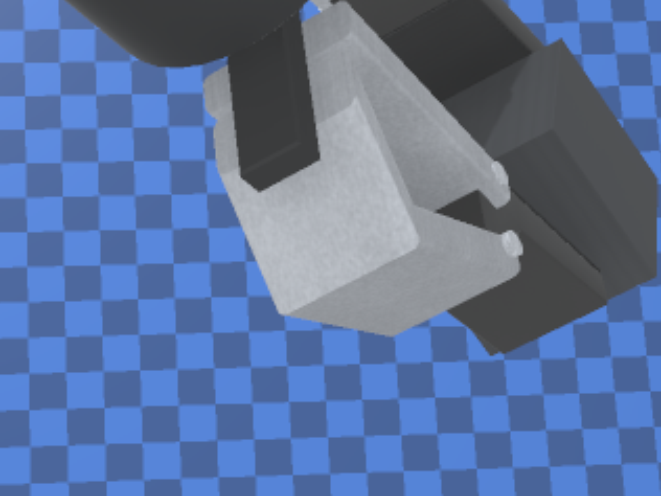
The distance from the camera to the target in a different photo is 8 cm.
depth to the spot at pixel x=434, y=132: 37.7 cm
